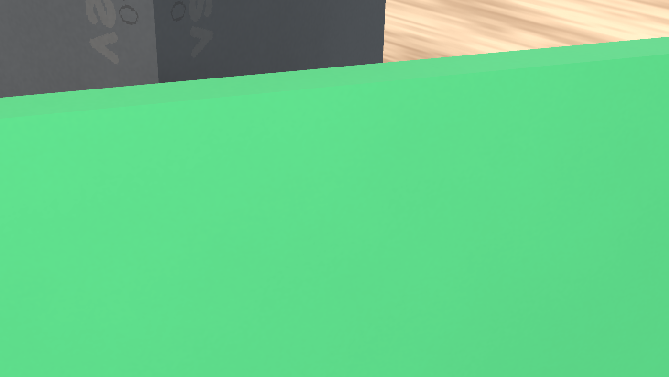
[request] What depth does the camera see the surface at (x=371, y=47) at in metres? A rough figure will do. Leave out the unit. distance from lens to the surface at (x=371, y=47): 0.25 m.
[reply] 0.25
